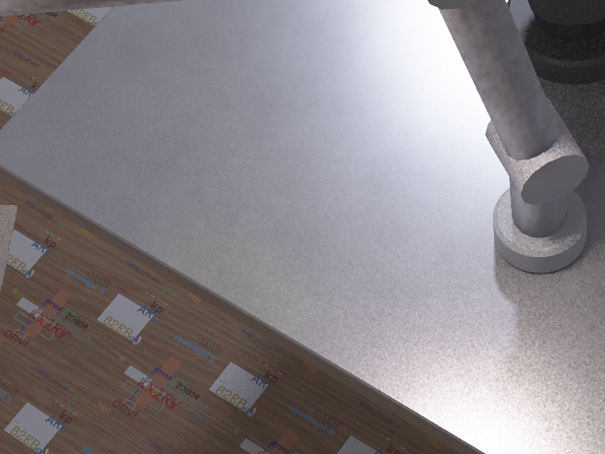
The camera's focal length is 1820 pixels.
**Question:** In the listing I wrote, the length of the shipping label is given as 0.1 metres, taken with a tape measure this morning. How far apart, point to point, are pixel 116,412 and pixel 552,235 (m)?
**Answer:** 1.01

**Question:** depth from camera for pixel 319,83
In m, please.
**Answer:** 1.76

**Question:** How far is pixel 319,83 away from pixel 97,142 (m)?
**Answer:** 0.22

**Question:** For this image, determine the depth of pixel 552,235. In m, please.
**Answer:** 1.6

